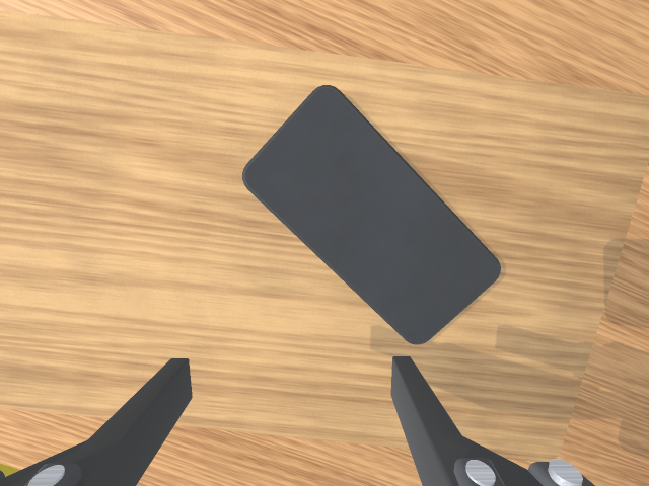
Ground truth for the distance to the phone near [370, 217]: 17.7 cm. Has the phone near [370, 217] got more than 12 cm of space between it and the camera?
Yes
